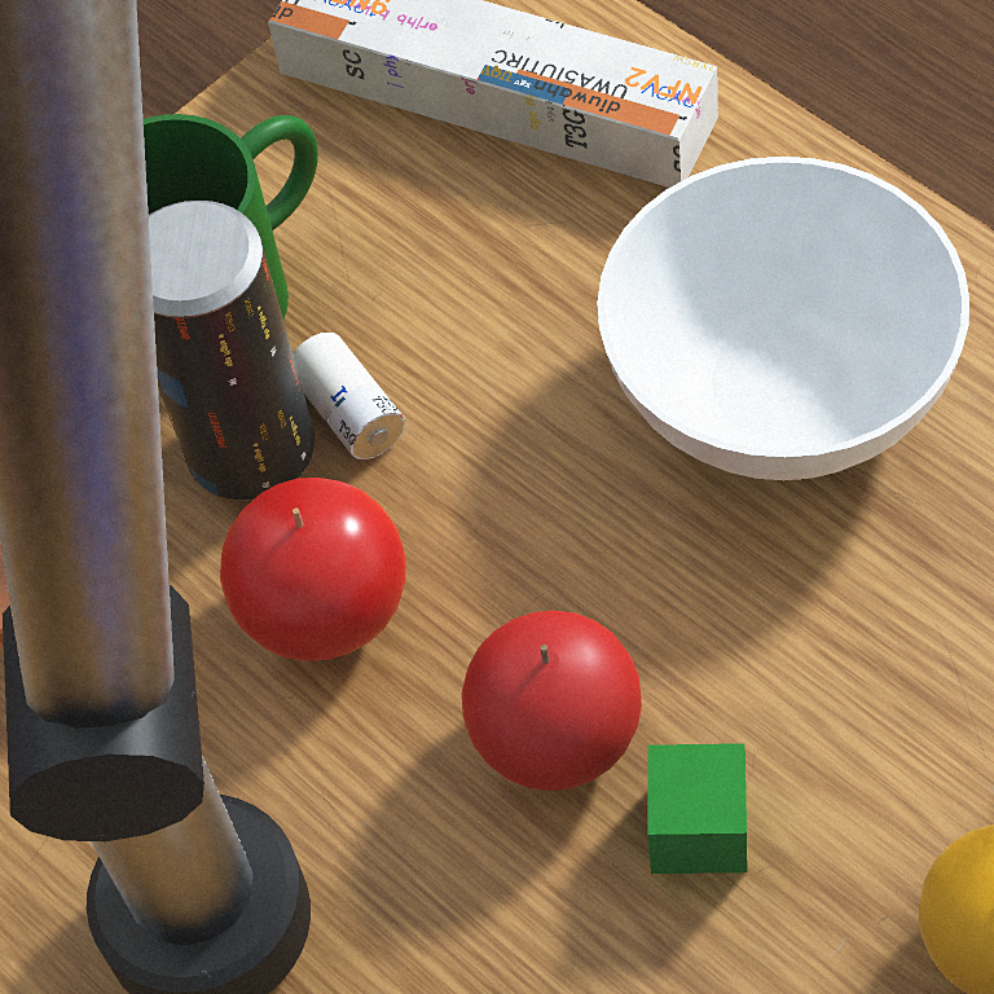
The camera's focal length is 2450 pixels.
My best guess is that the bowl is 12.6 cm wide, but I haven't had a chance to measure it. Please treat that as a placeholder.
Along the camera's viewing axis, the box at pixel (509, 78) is 105.9 cm out.
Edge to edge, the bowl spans 14.4 cm.
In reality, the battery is 2.6 cm wide.
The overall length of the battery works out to 5.6 cm.
